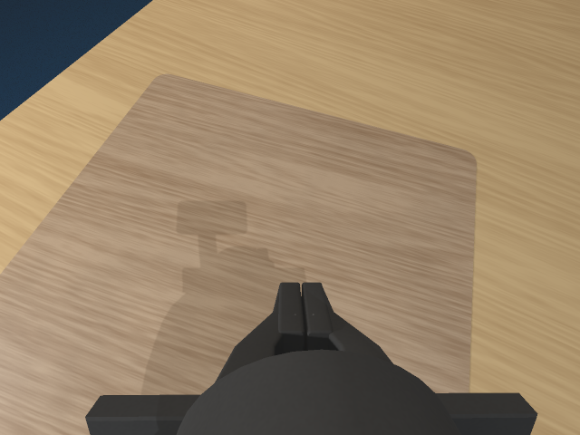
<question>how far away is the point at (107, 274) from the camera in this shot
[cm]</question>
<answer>24 centimetres</answer>
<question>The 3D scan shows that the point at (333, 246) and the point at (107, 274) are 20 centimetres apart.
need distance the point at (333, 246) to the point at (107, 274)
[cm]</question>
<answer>20 centimetres</answer>
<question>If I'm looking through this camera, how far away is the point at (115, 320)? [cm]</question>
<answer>22 centimetres</answer>
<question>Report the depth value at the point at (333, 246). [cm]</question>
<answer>25 centimetres</answer>
